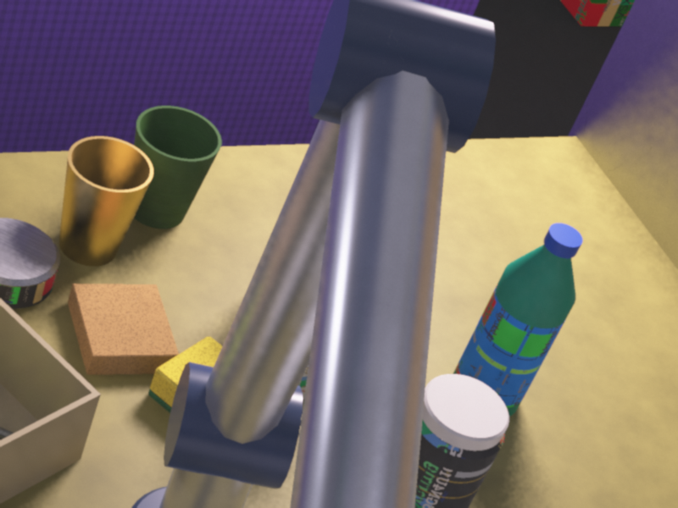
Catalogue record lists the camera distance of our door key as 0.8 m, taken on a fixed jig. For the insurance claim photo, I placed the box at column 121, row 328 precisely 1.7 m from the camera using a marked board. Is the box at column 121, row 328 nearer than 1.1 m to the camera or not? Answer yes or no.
No
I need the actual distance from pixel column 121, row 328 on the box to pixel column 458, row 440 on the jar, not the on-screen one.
Approximately 0.4 m
